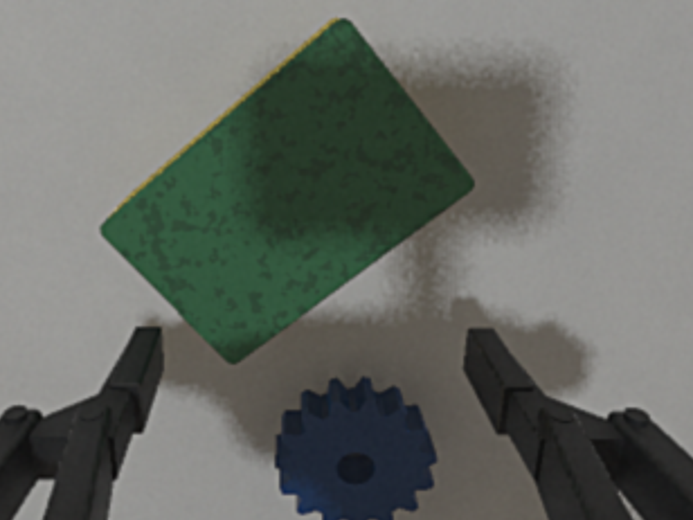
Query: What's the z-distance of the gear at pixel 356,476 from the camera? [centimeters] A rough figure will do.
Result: ~21 cm
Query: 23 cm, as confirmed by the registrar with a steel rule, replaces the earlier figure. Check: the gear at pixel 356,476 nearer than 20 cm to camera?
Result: no
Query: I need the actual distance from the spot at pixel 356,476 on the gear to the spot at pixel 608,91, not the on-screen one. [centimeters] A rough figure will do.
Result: ~16 cm
